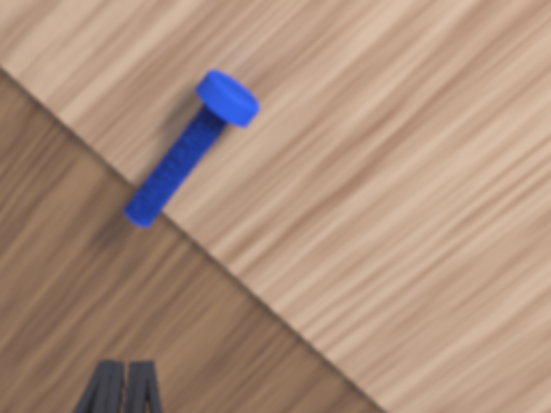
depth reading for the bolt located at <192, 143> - 0.253 m
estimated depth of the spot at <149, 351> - 0.302 m
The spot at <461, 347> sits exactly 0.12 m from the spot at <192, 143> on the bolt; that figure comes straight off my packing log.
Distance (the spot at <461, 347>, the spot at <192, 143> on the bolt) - 0.12 m
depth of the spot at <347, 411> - 0.31 m
